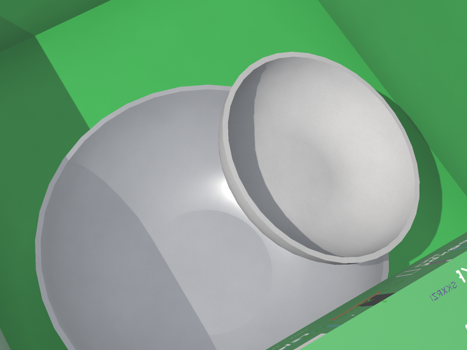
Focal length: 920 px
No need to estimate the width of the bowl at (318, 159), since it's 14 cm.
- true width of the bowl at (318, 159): 14 cm
